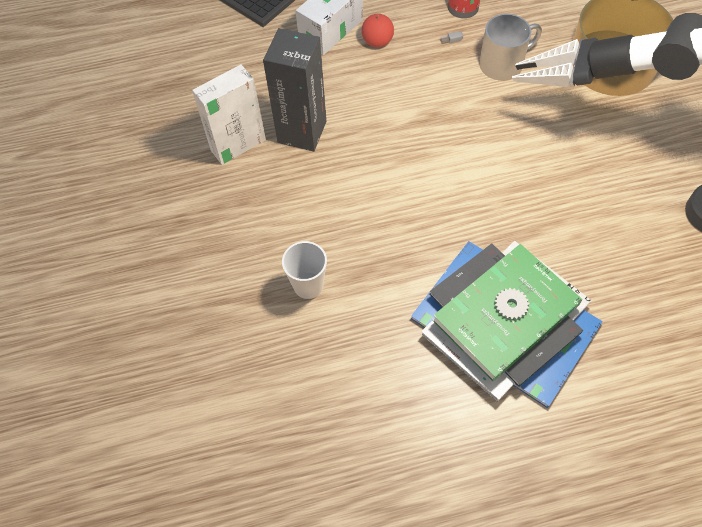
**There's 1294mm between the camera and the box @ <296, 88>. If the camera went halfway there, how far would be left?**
647mm

